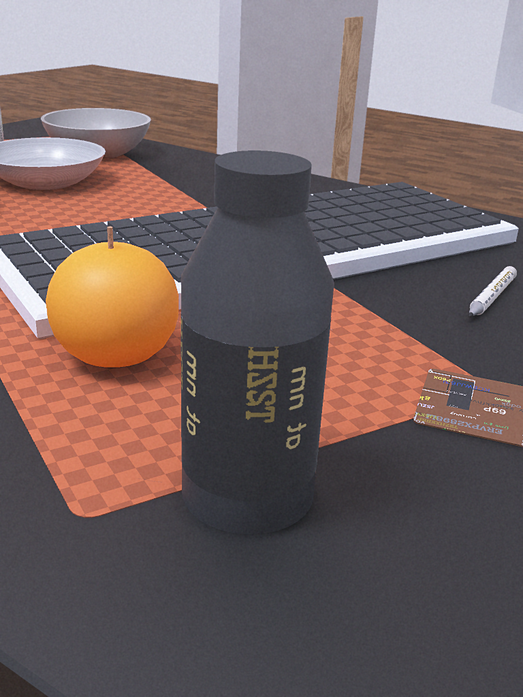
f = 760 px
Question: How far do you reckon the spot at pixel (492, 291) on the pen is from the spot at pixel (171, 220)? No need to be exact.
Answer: 9 inches.

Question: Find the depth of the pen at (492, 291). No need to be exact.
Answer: 18 inches.

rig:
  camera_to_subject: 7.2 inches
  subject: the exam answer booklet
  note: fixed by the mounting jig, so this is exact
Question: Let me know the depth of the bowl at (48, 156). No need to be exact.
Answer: 27 inches.

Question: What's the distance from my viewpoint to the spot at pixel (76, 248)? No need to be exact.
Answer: 18 inches.

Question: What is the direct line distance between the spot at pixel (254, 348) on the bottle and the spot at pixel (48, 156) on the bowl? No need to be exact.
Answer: 20 inches.

